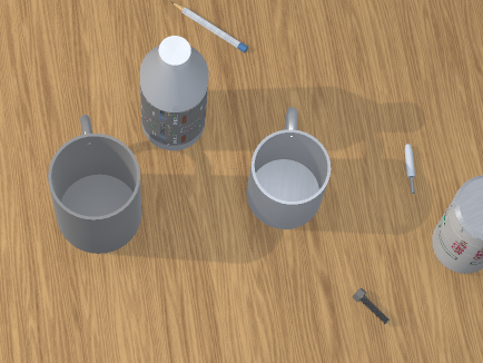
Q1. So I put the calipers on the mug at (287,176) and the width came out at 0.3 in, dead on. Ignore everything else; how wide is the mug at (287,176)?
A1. 0.3 in can't be right. It looks like about 0.3 feet.

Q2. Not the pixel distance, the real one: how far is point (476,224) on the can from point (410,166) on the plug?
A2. ~0.5 feet

